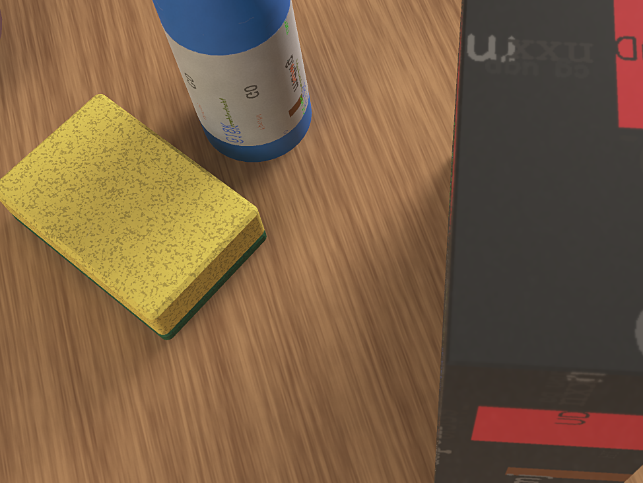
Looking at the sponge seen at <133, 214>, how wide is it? about 6.7 centimeters
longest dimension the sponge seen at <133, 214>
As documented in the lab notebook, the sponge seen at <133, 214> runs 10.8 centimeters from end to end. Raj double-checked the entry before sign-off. 10.8 centimeters
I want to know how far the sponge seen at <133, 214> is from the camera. about 41.1 centimeters
